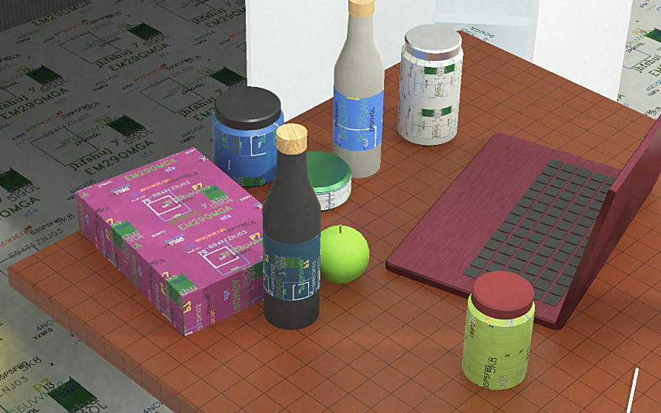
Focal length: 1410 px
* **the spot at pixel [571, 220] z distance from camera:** 1.64 meters
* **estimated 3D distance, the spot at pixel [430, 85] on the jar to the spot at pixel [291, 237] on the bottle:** 0.39 meters
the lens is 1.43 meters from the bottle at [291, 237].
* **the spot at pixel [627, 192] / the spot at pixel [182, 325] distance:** 0.49 meters
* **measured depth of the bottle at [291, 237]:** 1.43 meters
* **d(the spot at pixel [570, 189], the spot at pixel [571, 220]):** 0.06 meters
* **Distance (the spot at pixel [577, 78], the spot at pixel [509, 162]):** 0.68 meters
